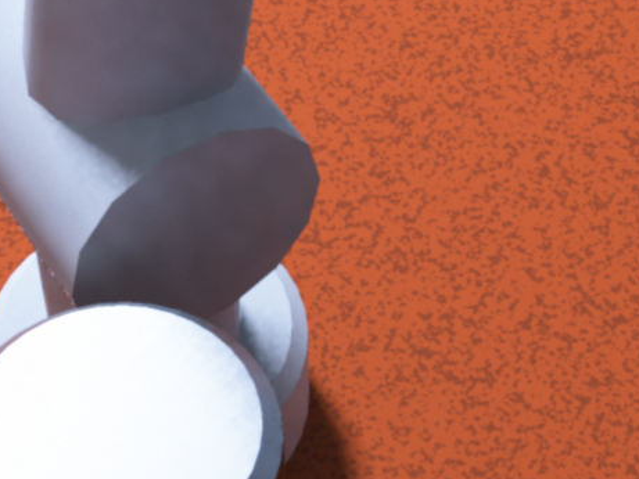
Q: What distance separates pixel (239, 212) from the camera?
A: Approximately 18.8 inches
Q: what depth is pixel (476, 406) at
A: Approximately 22.7 inches
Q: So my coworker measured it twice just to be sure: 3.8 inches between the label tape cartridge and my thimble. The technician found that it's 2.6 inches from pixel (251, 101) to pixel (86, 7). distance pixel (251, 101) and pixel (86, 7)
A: 2.6 inches
